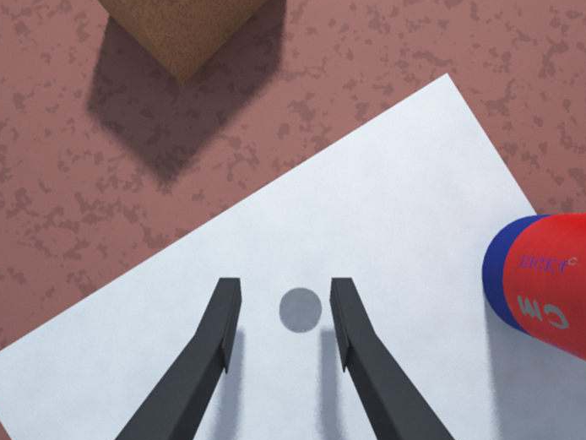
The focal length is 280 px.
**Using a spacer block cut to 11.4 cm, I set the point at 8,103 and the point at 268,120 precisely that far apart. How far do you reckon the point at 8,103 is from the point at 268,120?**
Based on your figure, 11.4 cm.

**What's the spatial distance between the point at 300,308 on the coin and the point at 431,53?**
Straight line: 12.9 cm.

